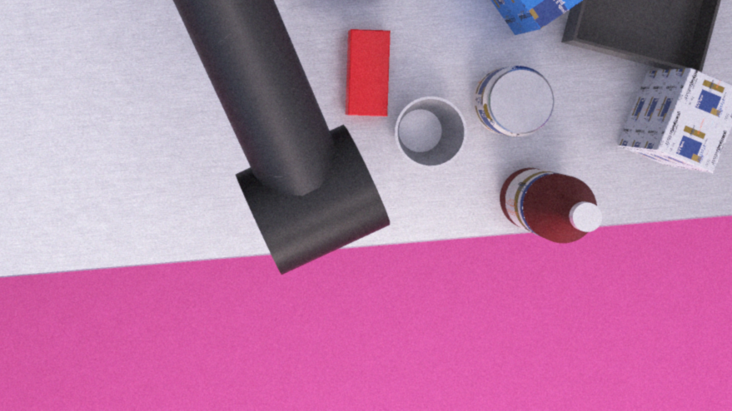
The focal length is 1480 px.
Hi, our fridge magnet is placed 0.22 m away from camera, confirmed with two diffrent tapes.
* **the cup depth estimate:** 1.83 m
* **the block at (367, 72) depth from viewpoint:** 1.78 m
